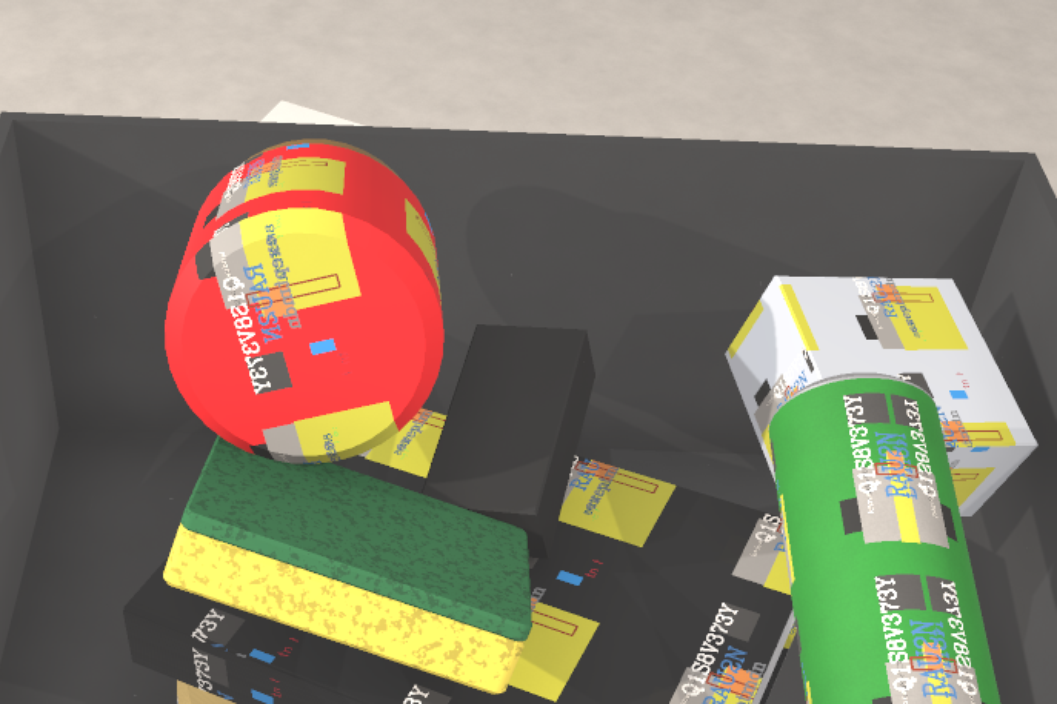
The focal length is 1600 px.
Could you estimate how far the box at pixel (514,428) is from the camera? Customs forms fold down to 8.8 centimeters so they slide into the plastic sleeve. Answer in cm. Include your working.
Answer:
True size ≈ 4.7 cm
Edge pixels: (448, 415), (576, 448)
Size in pixels = √((576 - 448)² + (448 - 415)²) = 132 px
Depth = focal length · true size / size in pixels = 1600 · 4.7 / 132 = 57.0 cm
